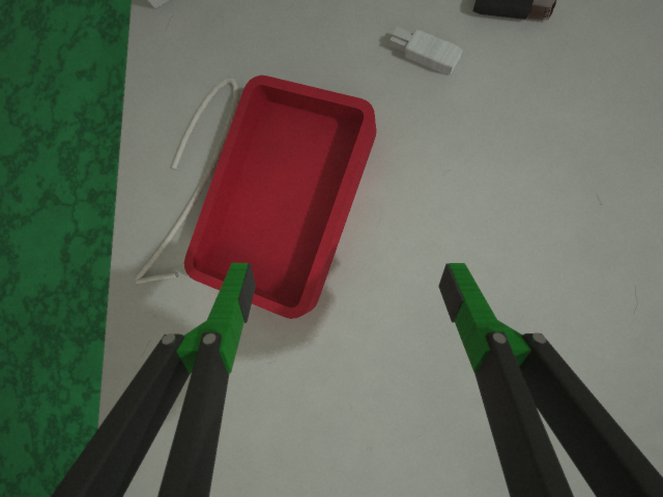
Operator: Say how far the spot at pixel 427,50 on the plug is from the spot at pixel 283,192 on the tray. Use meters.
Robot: 0.155m
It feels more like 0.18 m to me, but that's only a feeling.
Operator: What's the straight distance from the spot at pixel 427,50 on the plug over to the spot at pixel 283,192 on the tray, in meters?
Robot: 0.155m
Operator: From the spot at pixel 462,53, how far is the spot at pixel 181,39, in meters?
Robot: 0.251m
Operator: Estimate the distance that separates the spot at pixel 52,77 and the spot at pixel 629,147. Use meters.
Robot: 1.89m
